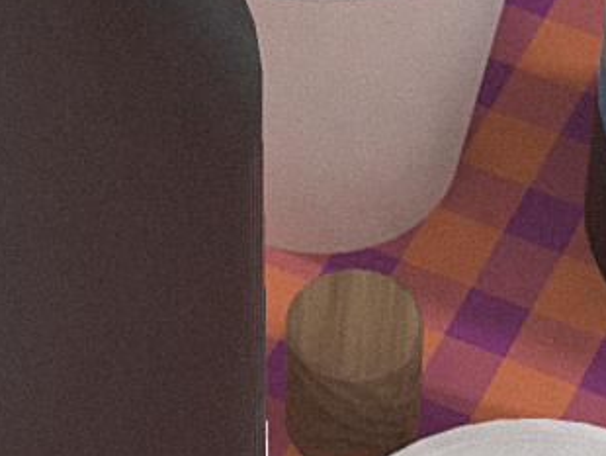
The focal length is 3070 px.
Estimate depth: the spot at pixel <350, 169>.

The depth is 62.7 centimeters.

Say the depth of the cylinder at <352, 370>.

Close to 59.4 centimeters.

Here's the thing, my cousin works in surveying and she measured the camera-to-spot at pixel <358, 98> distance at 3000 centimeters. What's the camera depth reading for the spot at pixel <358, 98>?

About 60.4 centimeters, going by the photo. Is 3000 centimeters a typo?

